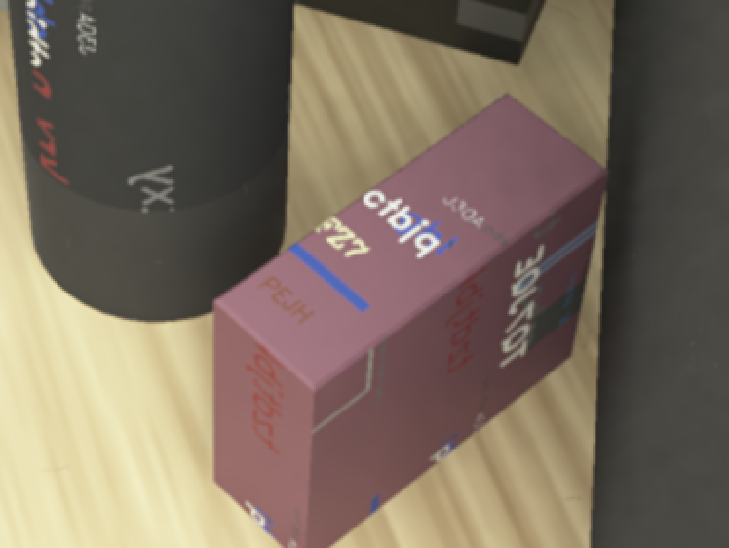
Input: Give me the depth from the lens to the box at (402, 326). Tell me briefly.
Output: That's 448 mm.
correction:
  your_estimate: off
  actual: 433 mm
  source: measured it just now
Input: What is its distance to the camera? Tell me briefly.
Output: 433 mm.
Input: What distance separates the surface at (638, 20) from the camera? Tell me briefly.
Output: It's 497 mm away.
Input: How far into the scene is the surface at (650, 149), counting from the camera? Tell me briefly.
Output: The depth is 440 mm.
